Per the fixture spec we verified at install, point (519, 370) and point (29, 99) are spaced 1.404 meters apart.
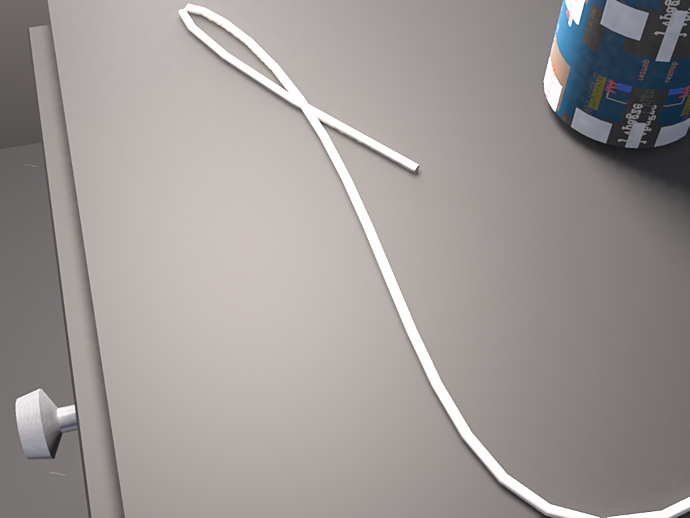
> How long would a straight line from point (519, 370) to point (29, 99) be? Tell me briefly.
1.404 meters, going by the figure you gave.
